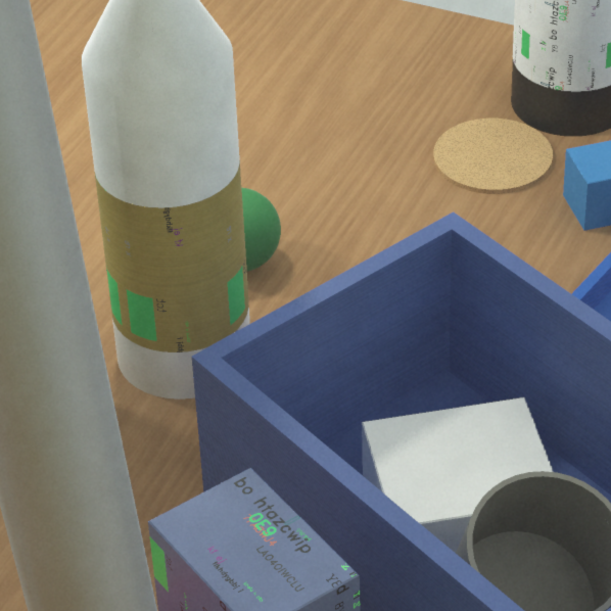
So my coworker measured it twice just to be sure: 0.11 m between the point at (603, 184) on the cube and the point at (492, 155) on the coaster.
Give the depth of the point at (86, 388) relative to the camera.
~0.774 m
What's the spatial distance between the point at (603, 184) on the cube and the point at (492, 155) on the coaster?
0.11 m
